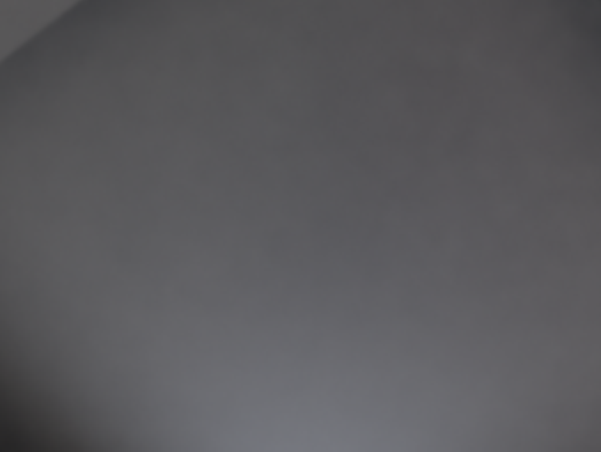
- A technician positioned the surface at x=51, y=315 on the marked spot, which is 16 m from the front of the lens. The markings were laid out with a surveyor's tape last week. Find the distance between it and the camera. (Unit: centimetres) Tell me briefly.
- 16 m can't be right. It looks like about 15.9 centimetres.
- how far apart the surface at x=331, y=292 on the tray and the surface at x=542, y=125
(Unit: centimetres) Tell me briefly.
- 4.4 centimetres or so.
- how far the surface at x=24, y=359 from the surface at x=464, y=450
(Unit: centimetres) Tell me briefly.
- ~8.1 centimetres
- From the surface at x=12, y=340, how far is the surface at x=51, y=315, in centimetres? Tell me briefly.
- Looks like 0.9 centimetres.
